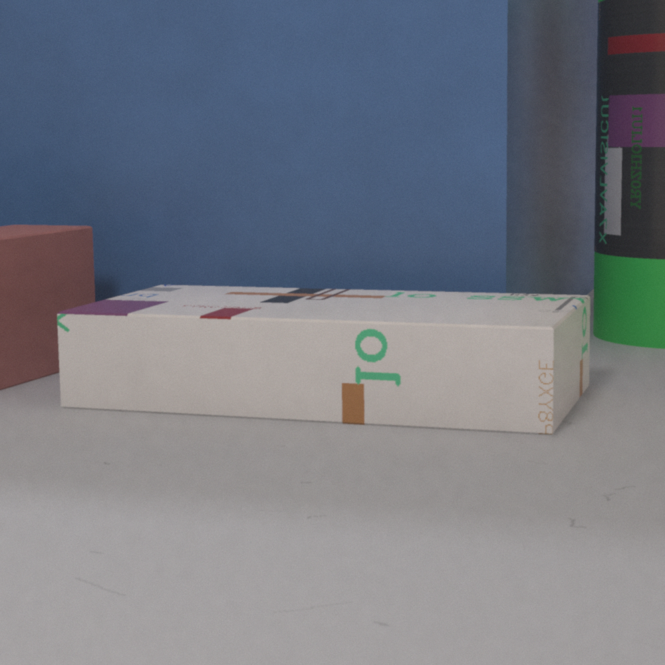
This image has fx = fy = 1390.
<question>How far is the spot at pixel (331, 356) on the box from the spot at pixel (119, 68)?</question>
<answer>about 8.5 inches</answer>
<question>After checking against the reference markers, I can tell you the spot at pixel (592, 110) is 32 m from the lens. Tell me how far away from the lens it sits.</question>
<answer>I think there's been a mix-up: it looks like 32.1 inches, not 32 m.</answer>
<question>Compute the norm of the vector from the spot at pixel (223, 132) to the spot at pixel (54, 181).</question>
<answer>about 3.4 inches</answer>
